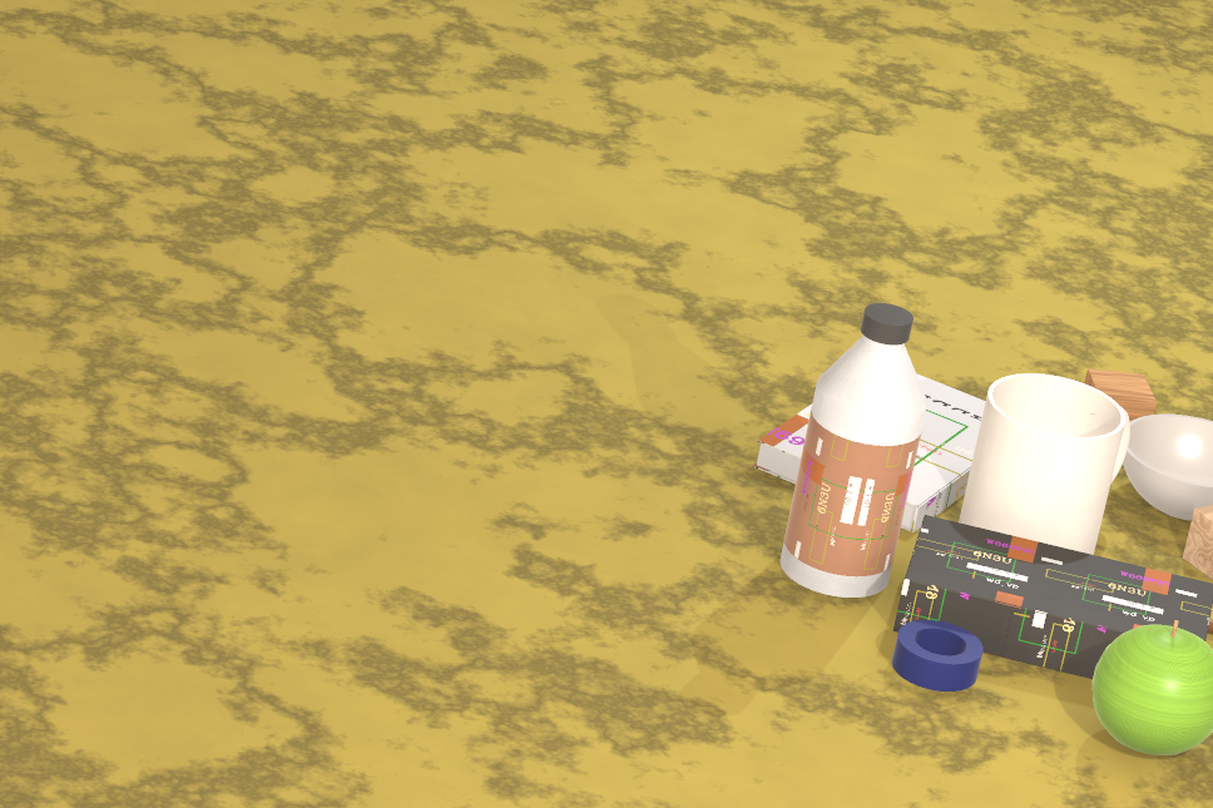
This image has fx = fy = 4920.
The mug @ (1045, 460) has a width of 0.09 m.
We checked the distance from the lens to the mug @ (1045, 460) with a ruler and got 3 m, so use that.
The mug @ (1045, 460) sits 3 m from the camera.
